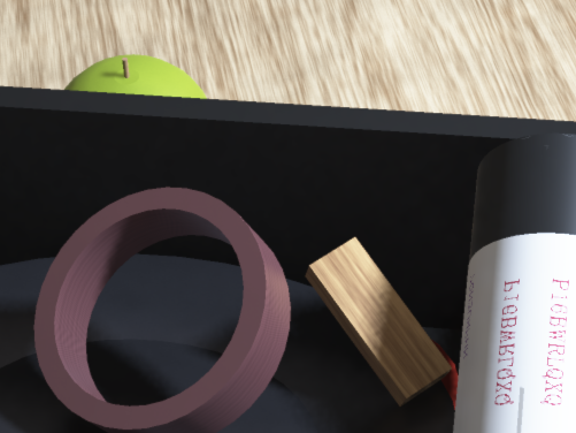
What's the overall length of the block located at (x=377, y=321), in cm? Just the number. 6.4
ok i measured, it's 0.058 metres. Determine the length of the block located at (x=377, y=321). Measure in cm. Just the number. 5.8
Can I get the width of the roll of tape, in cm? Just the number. 8.3
